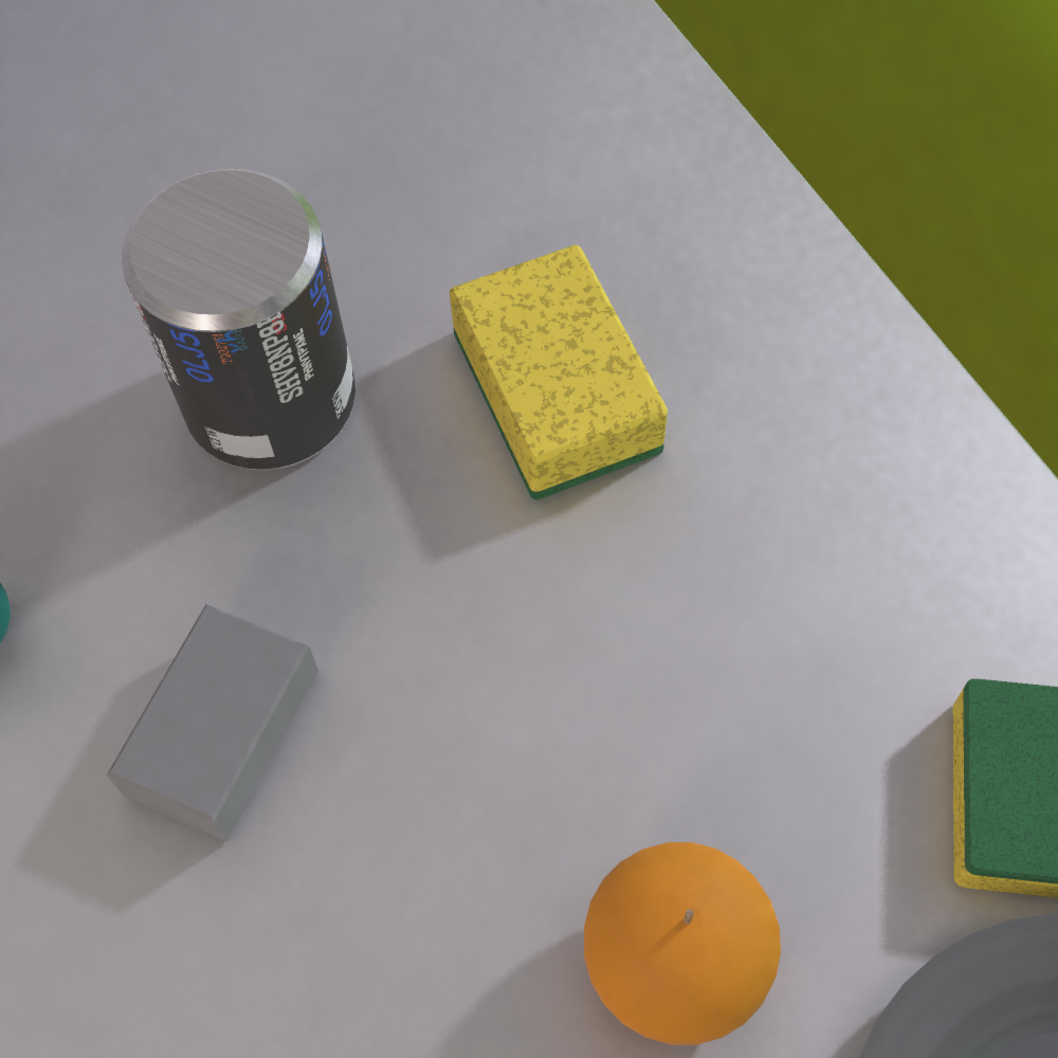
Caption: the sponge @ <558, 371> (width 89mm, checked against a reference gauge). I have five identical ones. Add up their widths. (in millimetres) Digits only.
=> 445
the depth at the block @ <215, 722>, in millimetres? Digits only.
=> 799
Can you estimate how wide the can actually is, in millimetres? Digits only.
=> 100
